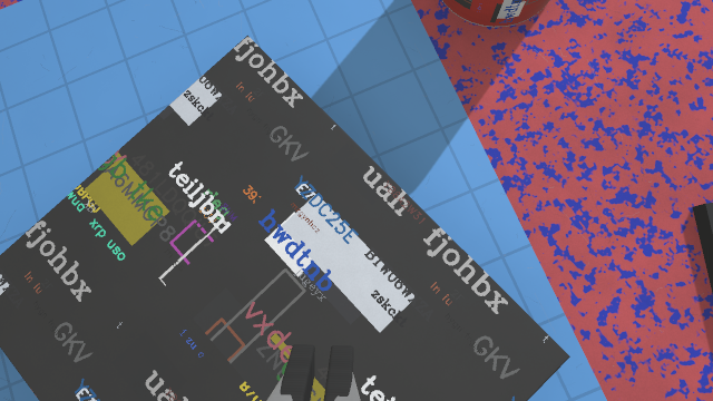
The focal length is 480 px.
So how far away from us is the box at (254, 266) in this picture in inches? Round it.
9 inches
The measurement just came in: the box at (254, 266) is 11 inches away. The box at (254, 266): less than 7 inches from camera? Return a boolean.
false
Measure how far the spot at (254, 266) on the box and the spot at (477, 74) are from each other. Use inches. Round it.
8 inches
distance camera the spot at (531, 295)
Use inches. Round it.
12 inches
